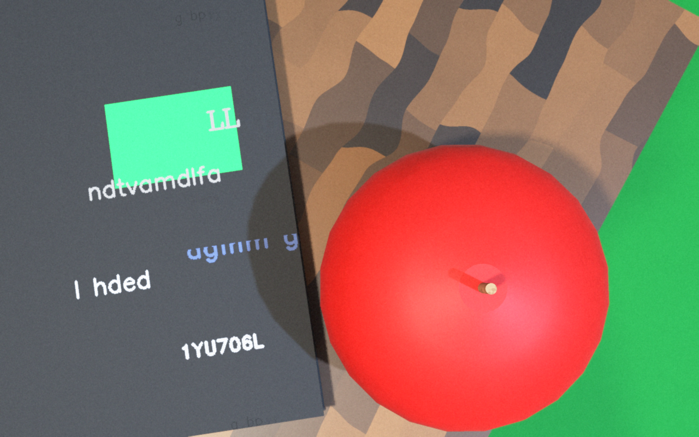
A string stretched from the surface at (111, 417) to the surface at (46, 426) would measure 0.02 m.
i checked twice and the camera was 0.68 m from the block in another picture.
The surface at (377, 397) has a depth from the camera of 0.202 m.
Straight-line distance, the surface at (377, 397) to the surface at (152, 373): 0.079 m.
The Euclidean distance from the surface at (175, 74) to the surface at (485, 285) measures 0.131 m.
